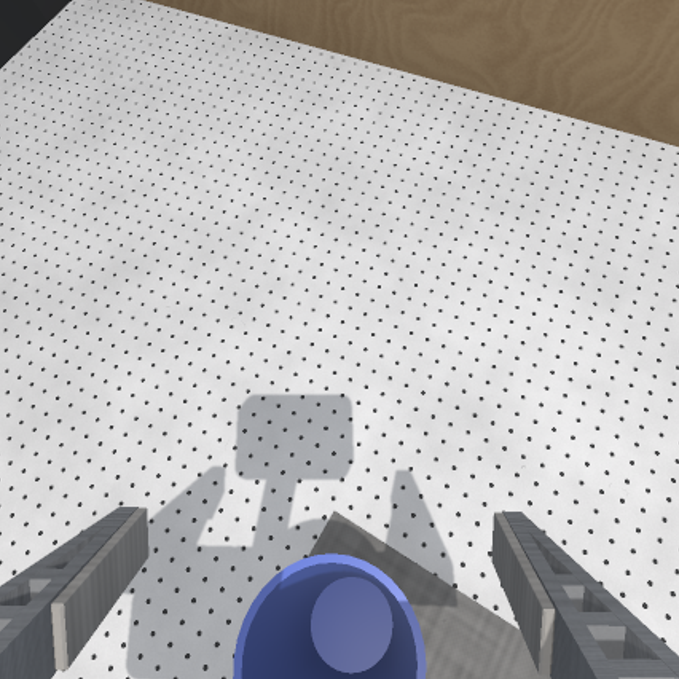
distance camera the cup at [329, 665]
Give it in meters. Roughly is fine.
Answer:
0.24 metres
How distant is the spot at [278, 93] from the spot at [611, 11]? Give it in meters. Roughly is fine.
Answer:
0.25 metres
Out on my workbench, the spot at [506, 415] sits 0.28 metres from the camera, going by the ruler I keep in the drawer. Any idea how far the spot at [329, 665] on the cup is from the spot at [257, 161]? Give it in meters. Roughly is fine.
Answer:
0.33 metres
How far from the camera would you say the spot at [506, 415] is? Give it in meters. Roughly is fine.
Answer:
0.28 metres
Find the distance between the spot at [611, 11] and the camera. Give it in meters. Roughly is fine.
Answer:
0.28 metres
